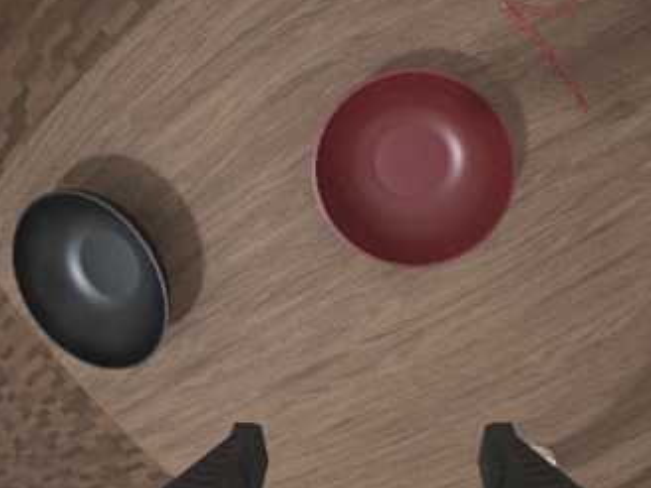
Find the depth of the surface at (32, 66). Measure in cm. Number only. 120.5
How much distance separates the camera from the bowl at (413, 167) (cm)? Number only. 34
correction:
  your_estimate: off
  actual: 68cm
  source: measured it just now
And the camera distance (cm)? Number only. 68
